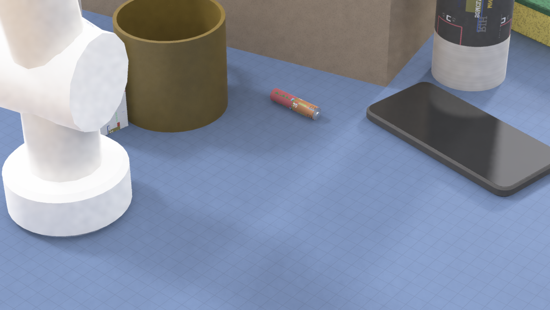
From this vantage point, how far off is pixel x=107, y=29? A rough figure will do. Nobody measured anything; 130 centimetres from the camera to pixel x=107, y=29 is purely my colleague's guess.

About 104 centimetres

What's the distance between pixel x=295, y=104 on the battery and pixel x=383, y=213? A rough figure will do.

About 14 centimetres

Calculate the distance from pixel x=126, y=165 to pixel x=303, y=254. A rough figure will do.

About 13 centimetres

